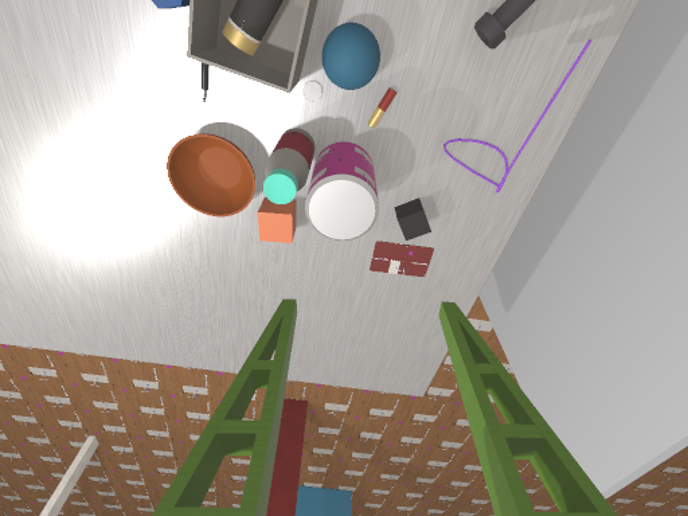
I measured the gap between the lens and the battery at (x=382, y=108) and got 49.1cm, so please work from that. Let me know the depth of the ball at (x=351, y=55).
40.2cm
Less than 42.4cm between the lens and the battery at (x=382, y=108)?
No
